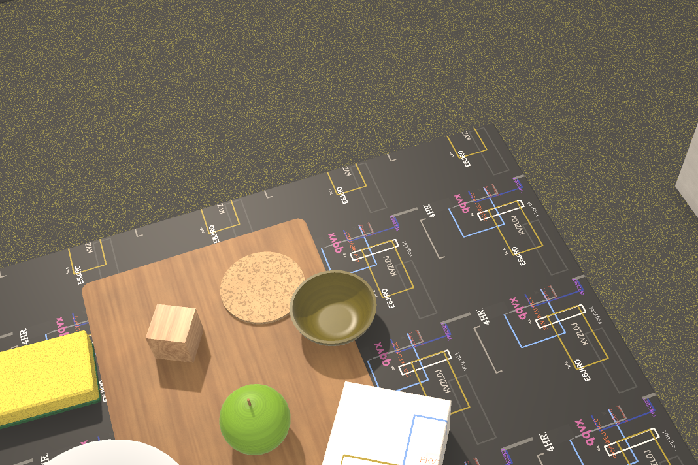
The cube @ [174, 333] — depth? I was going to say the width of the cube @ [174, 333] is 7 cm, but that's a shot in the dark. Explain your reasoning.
Actual size ≈ 5.4 cm
Edge pixels: (148, 330), (201, 336)
Size in pixels = √((201 - 148)² + (336 - 330)²) = 53 px
Focal length ≈ 900 px
Distance = focal length × actual size / size in pixels = 900 × 5.4 / 53 = 91.7 cm
